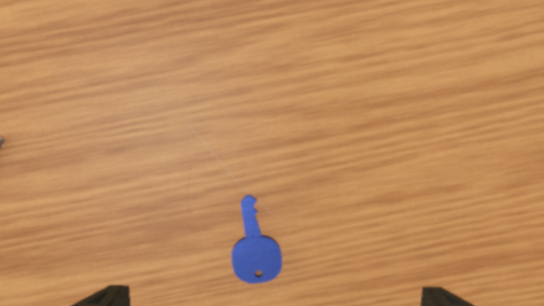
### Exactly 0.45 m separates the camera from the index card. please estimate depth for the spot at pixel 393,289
0.245 m

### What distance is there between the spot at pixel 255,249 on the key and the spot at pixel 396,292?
0.078 m

